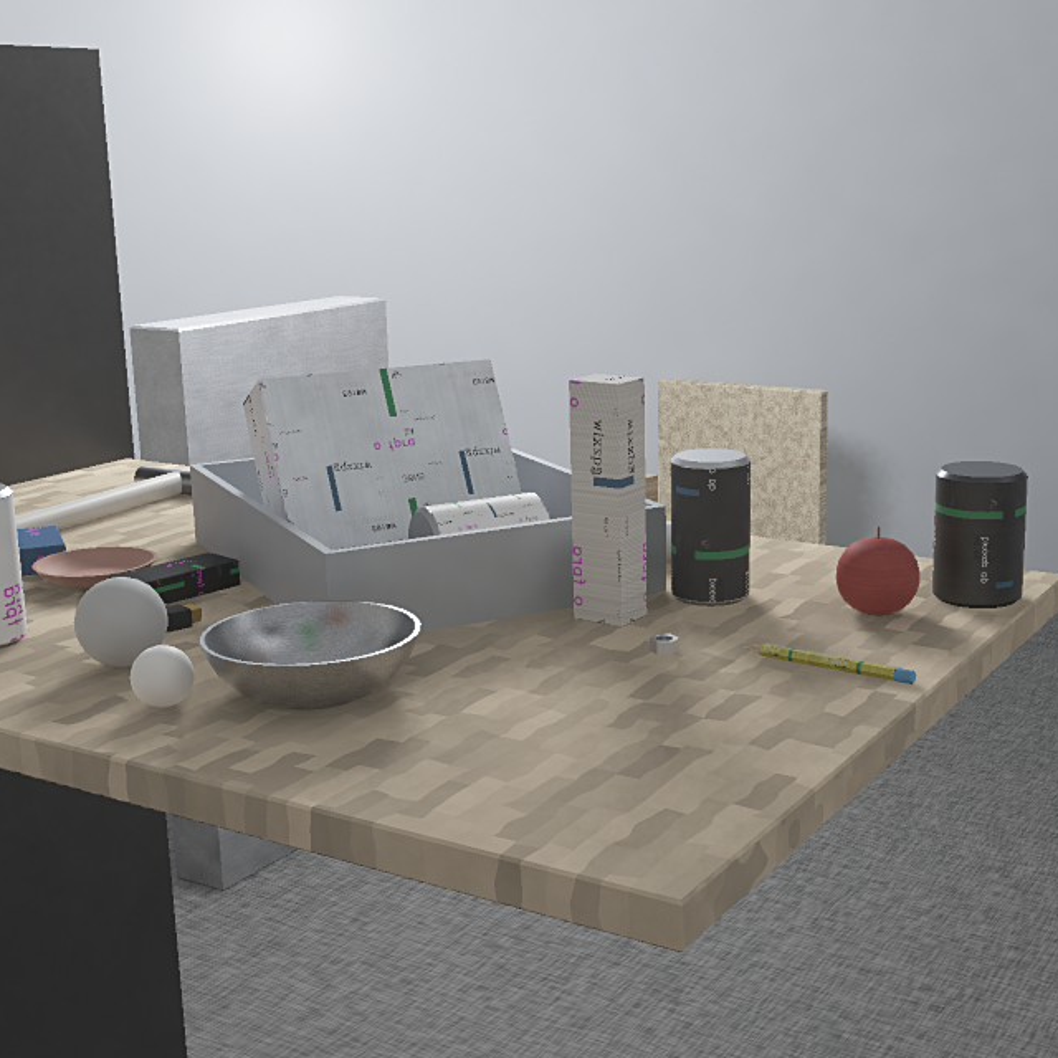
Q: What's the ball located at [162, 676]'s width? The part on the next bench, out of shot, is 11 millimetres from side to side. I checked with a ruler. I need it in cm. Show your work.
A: Distance ≈ 110.7 cm
Endpoints: (131, 676), (194, 676)
Size in the image = 194 − 131 = 63 px
Focal length ≈ 1620 px
Actual size = distance × size in the image ÷ focal length = 110.7 × 63 ÷ 1620 = 4.3 cm
